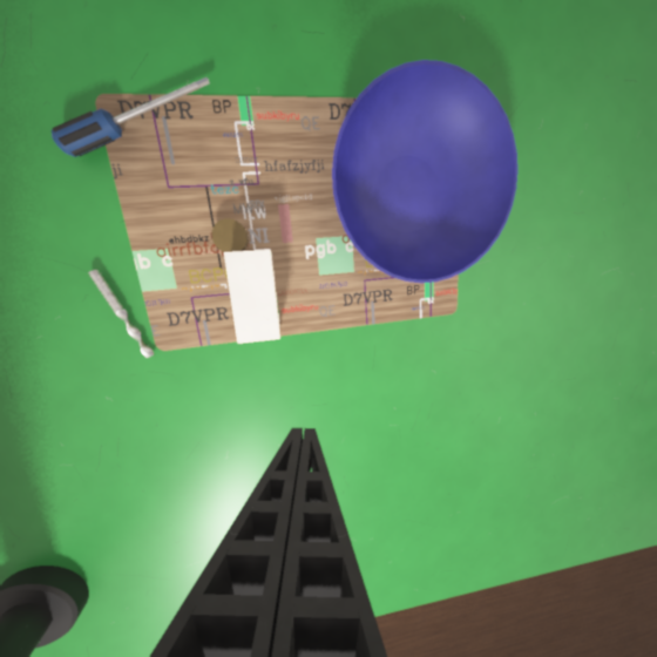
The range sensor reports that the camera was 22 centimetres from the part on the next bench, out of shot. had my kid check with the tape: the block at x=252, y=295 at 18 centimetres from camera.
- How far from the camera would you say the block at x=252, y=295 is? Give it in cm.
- 18 cm
